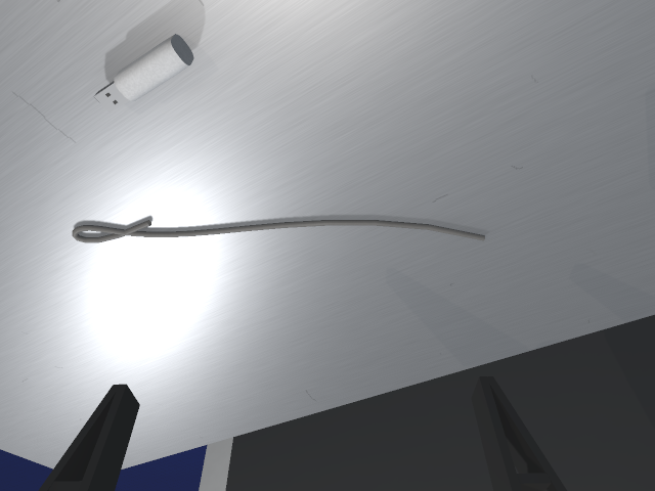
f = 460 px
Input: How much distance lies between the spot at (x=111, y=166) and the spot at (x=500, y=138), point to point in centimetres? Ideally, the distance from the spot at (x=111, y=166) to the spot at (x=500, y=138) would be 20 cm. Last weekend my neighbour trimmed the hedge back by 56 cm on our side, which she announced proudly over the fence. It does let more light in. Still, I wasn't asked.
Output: 17.7 cm or so.
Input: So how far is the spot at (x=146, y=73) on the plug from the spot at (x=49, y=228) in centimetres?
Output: ~11.8 cm
